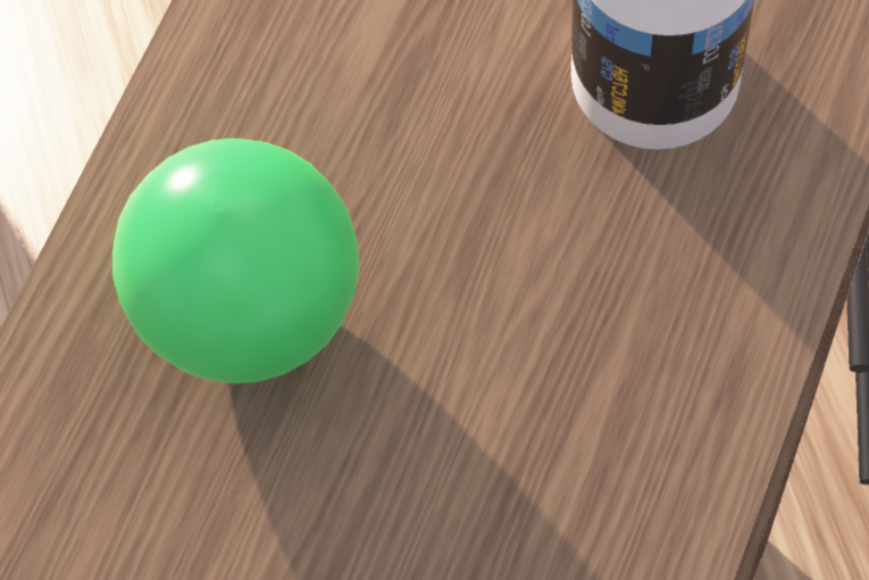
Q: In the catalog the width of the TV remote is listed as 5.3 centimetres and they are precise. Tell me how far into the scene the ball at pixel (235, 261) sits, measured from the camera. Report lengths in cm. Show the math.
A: Actual span ≈ 6.5 cm
Opposite edges: (149, 174), (322, 347)
Apparent span = √((322 − 149)² + (347 − 174)²) = 245 px
Focal length ≈ 2090 px
Distance = focal length × actual span ÷ apparent span = 2090 × 6.5 ÷ 245 = 55.4 cm
